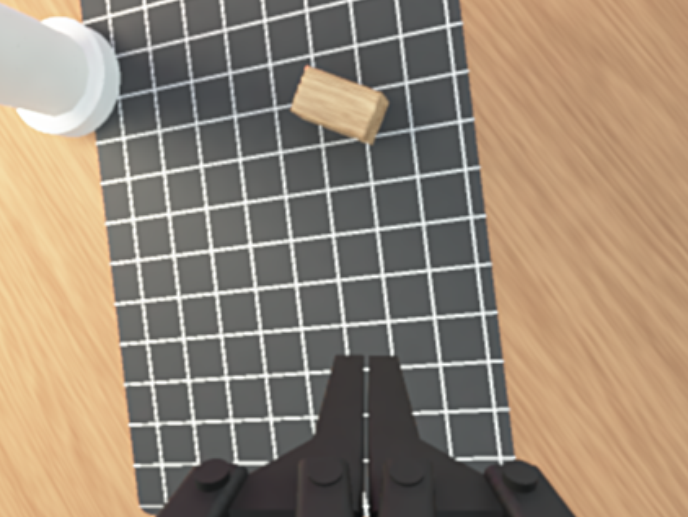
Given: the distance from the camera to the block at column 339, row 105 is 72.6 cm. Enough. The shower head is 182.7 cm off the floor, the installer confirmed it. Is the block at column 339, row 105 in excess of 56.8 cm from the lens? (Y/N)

Y

